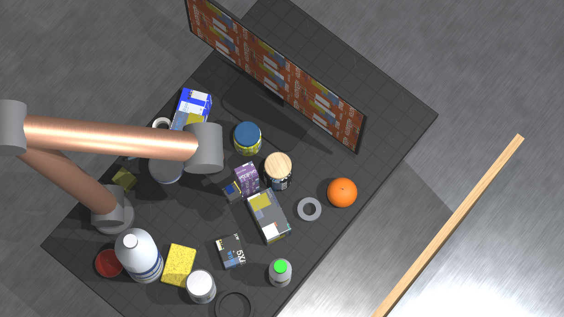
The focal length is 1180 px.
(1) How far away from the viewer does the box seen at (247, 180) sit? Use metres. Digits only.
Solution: 2.7
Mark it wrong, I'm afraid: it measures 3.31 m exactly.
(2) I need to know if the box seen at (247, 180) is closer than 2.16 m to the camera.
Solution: no
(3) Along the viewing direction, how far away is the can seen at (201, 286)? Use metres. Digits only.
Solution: 3.31
